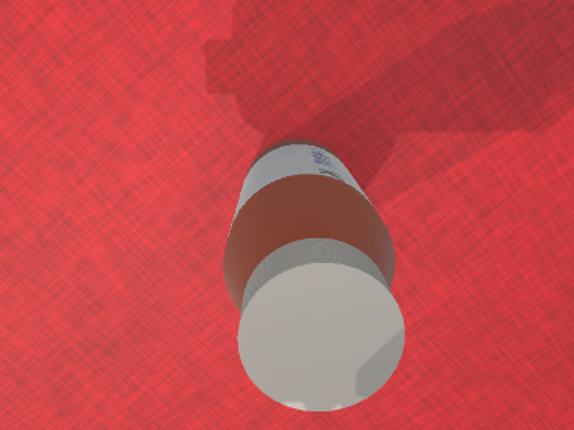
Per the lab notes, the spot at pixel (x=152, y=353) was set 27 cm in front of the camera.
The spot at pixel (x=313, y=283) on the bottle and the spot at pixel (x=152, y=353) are 19 cm apart.
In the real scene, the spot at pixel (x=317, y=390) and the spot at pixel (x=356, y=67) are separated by 16 cm, point to point.
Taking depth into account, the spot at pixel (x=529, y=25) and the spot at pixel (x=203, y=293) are 20 cm apart.
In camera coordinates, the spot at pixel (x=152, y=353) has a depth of 27 cm.
